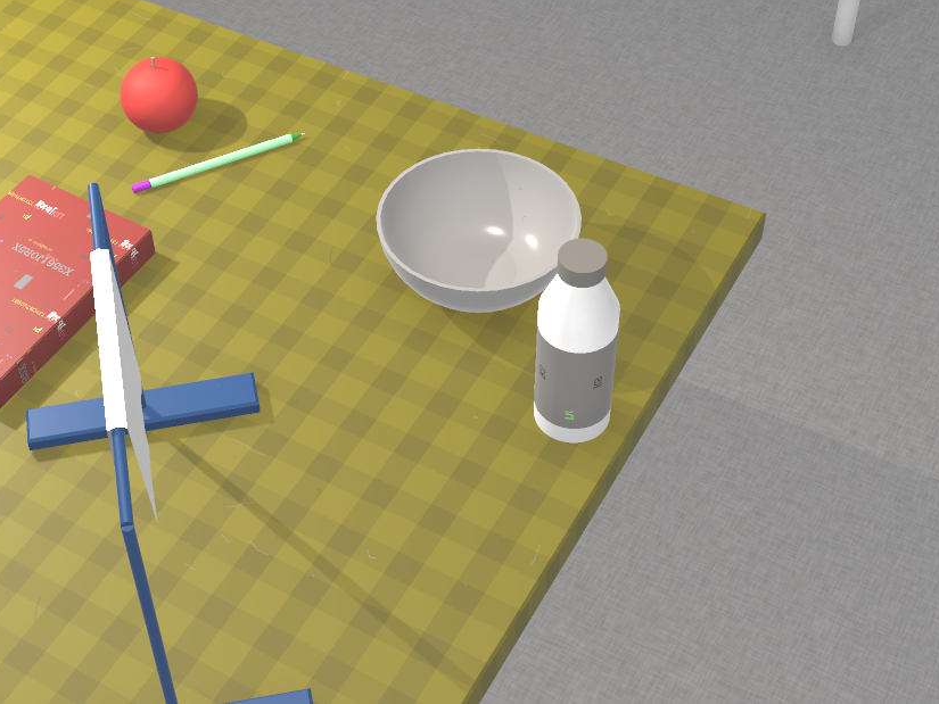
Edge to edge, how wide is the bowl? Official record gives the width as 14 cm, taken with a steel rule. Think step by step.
Actual span = 14.0 cm (as stated)
Answer: 14.0 cm
